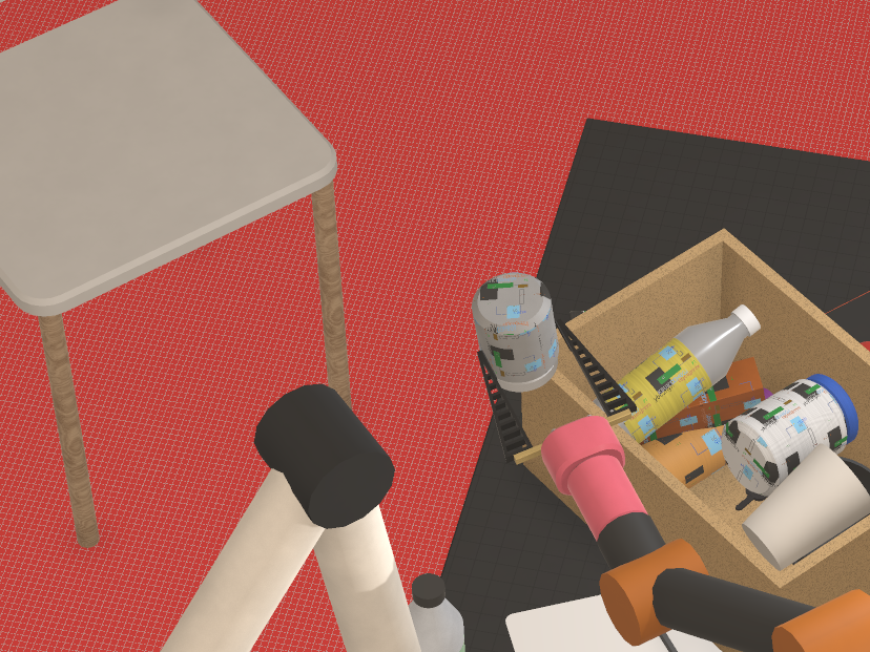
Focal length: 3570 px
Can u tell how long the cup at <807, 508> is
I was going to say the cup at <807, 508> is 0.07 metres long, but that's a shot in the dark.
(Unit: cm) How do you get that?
Depth ≈ 332.7 cm
Edge pixels: (765, 558), (851, 471)
Apparent size = sqrt((851 - 765)^2 + (558 - 471)^2) = 122 px
Real size = depth * apparent size / focal length = 332.7 * 122 / 3570 = 11.4 cm
